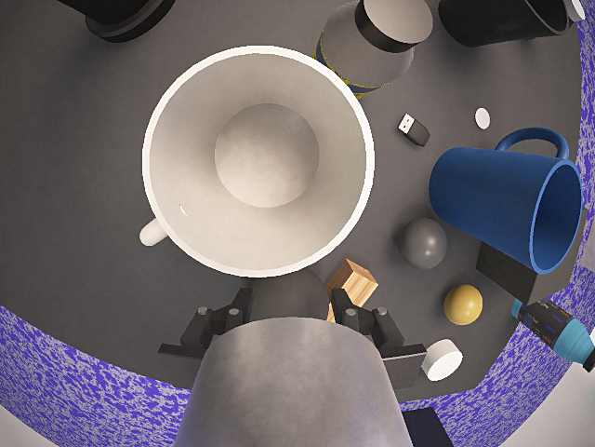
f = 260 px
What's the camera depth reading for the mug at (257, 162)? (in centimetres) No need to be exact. 19 cm.
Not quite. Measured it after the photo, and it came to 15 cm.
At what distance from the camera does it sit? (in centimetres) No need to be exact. 15 cm.
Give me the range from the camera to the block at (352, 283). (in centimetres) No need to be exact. 16 cm.
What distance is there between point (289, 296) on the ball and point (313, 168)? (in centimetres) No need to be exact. 8 cm.
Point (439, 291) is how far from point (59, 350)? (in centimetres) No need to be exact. 165 cm.
